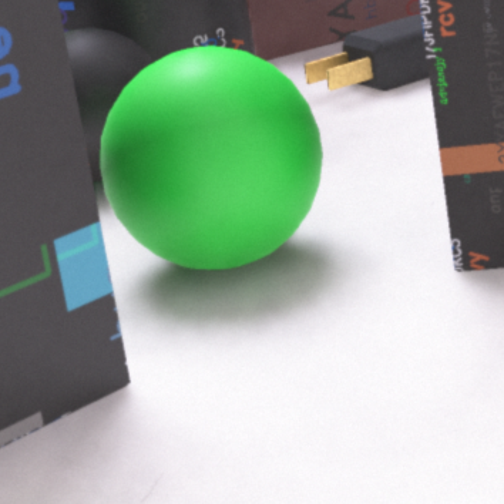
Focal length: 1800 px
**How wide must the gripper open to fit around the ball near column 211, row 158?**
5.1 cm

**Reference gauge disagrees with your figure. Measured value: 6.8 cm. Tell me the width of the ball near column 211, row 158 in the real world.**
6.8 cm

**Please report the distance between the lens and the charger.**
73 cm

